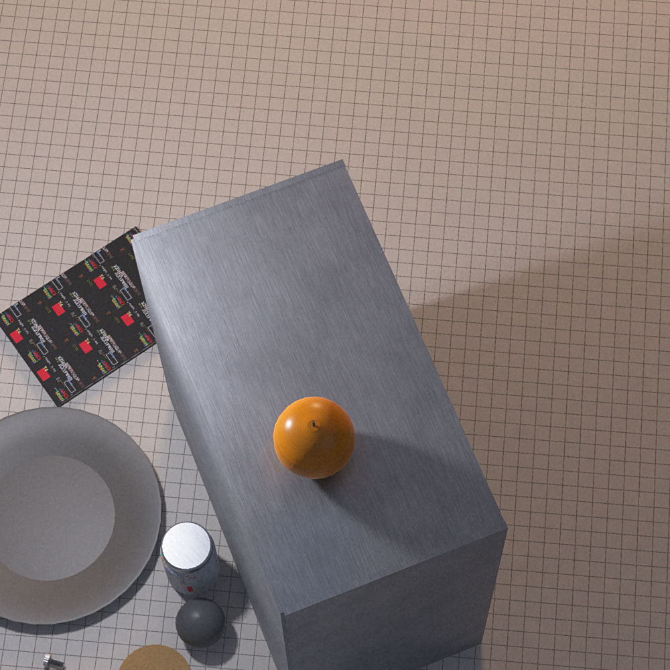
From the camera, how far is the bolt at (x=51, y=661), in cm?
235 cm
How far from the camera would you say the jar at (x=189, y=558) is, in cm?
229 cm
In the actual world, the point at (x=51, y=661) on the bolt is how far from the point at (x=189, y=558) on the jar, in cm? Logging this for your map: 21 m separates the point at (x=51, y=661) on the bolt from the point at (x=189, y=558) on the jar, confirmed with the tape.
21 m can't be right. It looks like about 21 cm.
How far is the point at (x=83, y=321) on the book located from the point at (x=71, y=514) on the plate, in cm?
24 cm
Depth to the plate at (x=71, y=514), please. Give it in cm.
242 cm
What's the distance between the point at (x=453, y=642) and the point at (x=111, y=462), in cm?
46 cm
